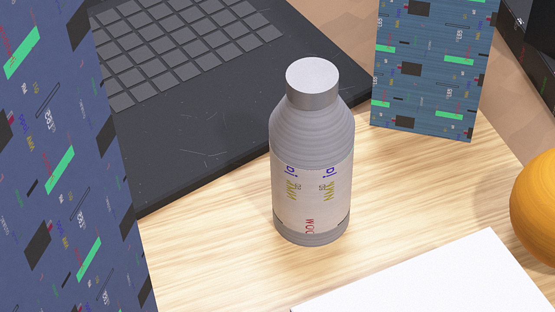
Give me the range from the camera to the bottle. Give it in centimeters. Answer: 50.1 cm
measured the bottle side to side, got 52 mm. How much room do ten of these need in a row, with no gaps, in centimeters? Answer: 52 cm
